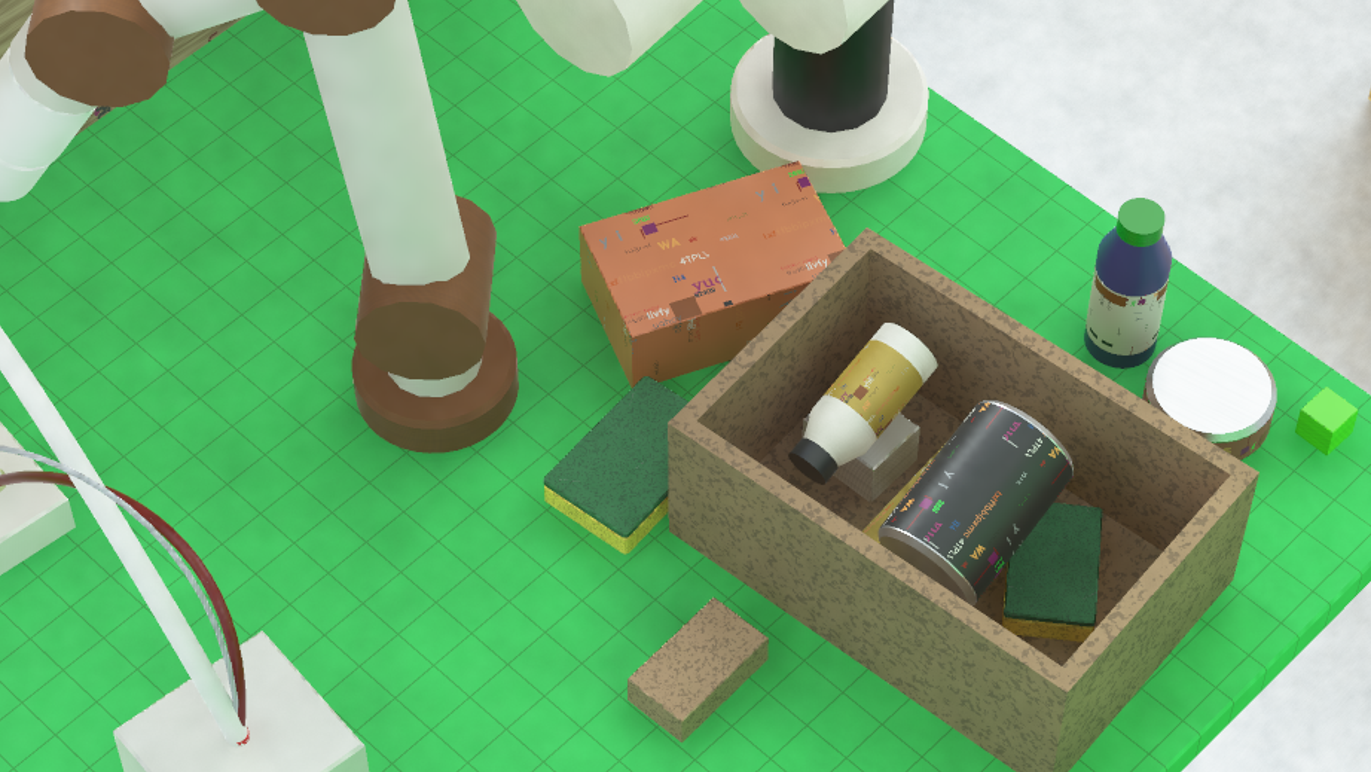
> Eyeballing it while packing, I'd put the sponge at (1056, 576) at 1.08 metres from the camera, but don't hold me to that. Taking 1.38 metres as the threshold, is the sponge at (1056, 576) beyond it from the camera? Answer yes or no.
Yes.
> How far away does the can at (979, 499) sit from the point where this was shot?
~1.94 metres.
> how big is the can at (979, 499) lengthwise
~0.12 metres.
